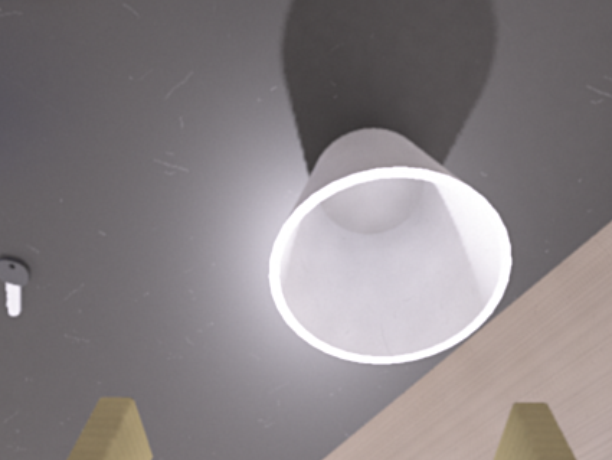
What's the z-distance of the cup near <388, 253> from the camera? around 24cm
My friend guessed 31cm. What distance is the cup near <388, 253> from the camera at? around 24cm
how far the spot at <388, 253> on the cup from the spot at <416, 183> around 4cm
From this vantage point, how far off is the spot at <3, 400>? around 34cm
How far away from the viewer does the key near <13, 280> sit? around 28cm
